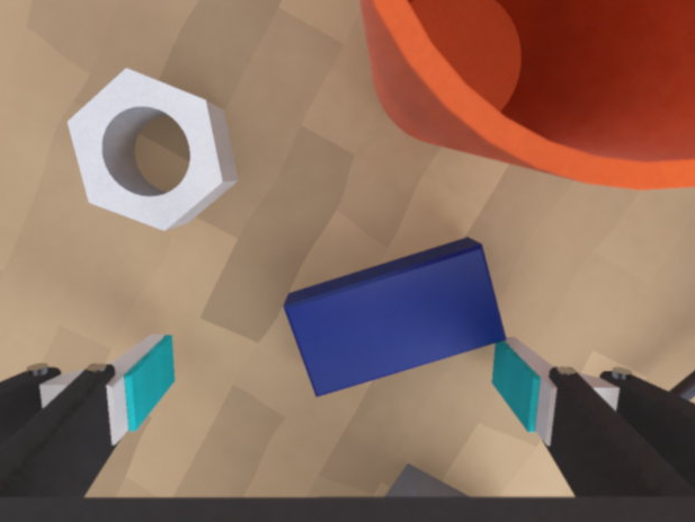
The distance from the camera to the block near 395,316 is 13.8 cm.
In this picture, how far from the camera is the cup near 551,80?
The depth is 11.8 cm.
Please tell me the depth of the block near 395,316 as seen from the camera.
13.8 cm.
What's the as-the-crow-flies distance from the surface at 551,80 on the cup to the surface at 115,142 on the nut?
Straight line: 12.3 cm.
